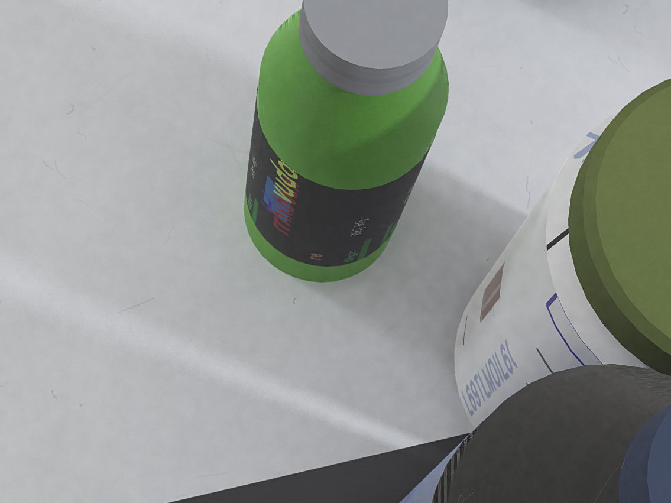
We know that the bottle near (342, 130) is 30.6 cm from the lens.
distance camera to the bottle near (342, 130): 30.6 cm
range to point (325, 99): 30.1 cm
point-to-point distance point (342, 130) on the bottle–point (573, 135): 13.4 cm
